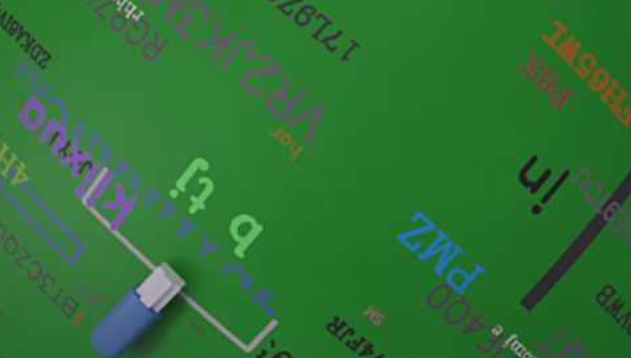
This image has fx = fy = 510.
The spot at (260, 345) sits 19.1 cm from the camera.
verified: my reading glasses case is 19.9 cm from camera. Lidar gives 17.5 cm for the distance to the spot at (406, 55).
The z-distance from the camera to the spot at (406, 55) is 17.5 cm.
